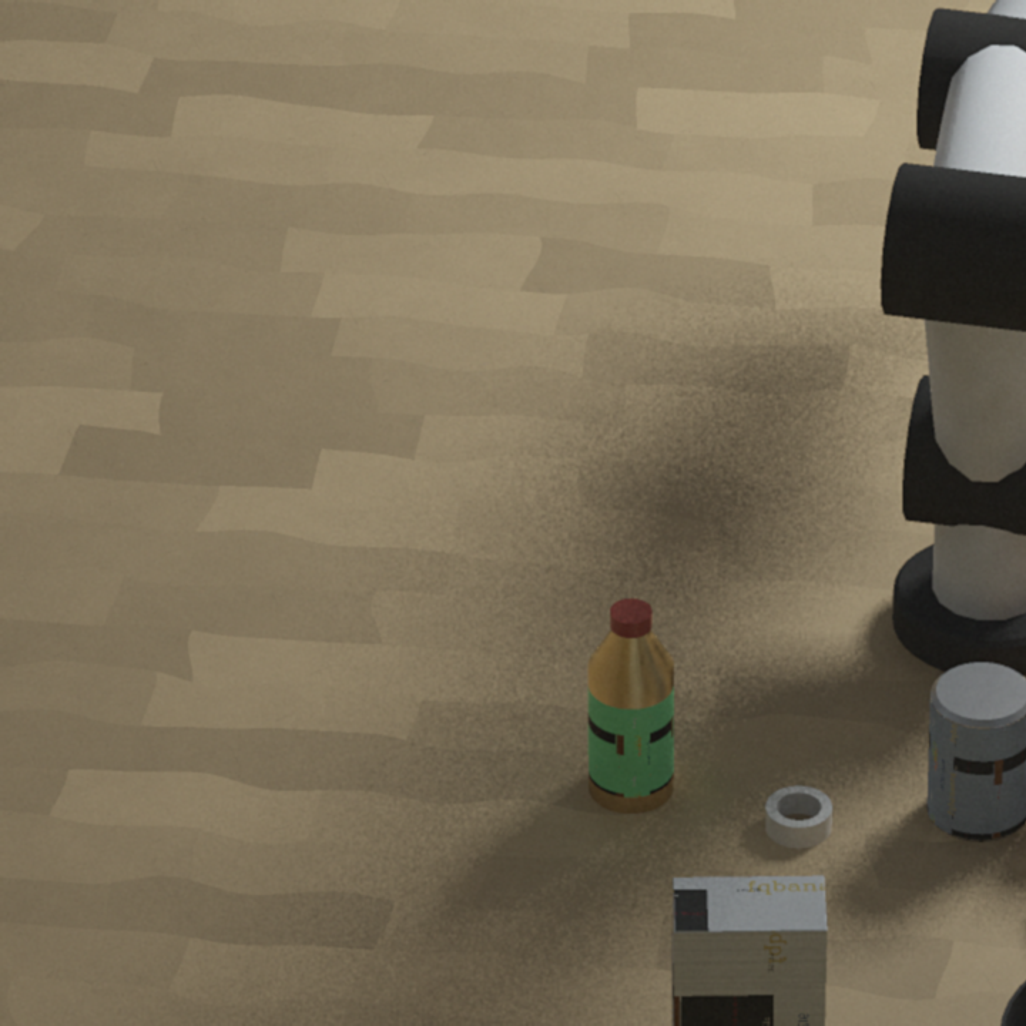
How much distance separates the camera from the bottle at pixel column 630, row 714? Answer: It's 5.35 meters away.
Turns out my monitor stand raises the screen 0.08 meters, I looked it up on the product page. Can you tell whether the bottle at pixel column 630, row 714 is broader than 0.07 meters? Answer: No.
